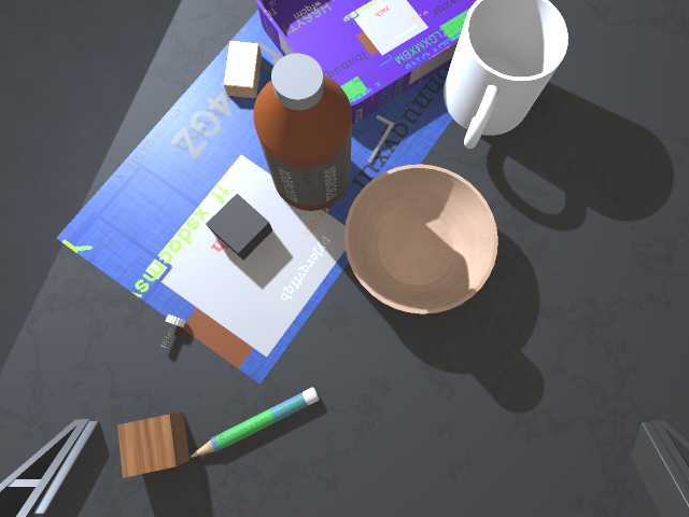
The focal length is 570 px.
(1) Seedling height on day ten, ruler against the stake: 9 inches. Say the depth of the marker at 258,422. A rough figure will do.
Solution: 17 inches
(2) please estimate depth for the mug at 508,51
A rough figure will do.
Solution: 19 inches
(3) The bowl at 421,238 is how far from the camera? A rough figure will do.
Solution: 19 inches
